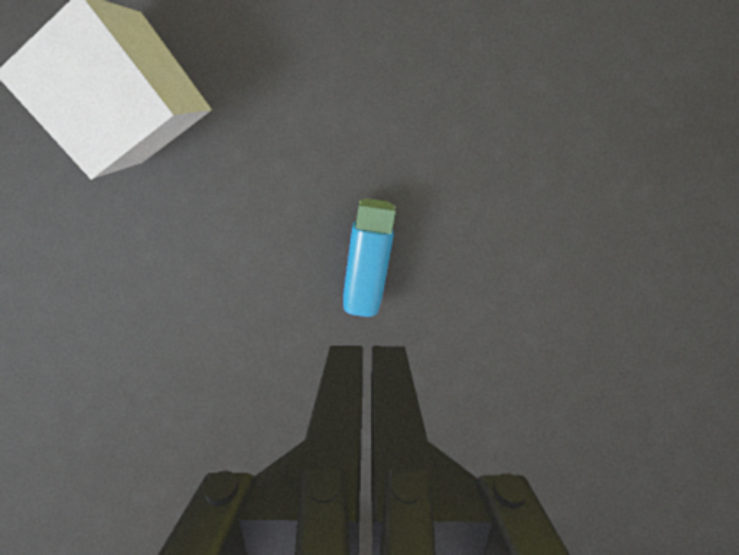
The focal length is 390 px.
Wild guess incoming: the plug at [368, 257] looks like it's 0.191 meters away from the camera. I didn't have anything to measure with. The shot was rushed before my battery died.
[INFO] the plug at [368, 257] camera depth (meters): 0.162
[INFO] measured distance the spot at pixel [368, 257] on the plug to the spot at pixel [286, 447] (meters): 0.14
